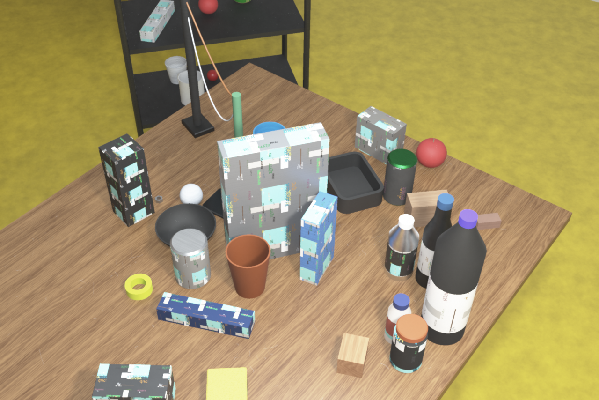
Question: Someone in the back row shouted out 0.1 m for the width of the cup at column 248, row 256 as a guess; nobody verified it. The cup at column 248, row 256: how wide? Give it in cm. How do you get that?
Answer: Depth ≈ 143.6 cm
Endpoints: (229, 266), (267, 266)
Size in pixels = 267 - 229 = 38 px
Focal length ≈ 740 px
Actual size = depth · size in pixels / focal length = 143.6 · 38 / 740 = 7.4 cm
